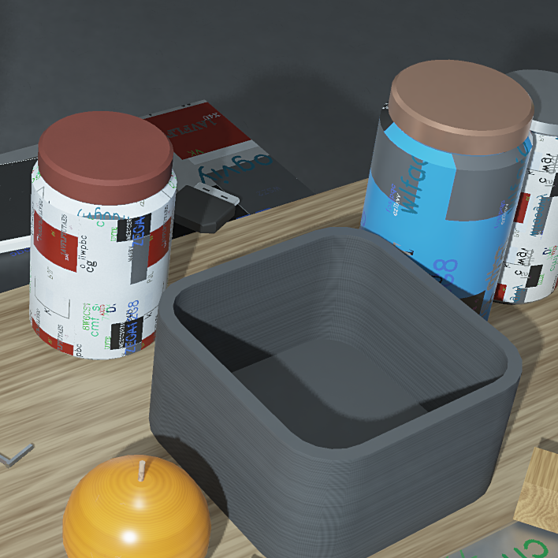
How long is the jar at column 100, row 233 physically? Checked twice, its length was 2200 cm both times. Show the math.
2200 cm can't be right, so I'll go by the picture.
Distance from the camera ≈ 77.7 cm
Edge pixels: (99, 359), (105, 111)
Span in pixels = √((105 - 99)² + (359 - 111)²) = 248 px
Focal length ≈ 1510 px
True span = distance from the camera · span in pixels / focal length = 77.7 · 248 / 1510 = 12.8 cm
